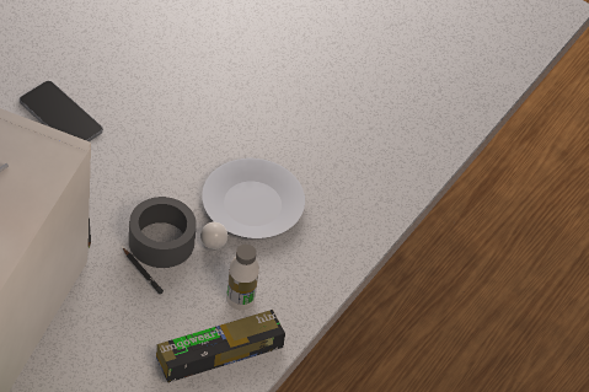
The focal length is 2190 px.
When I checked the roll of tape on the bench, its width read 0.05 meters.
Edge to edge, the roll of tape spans 0.05 meters.
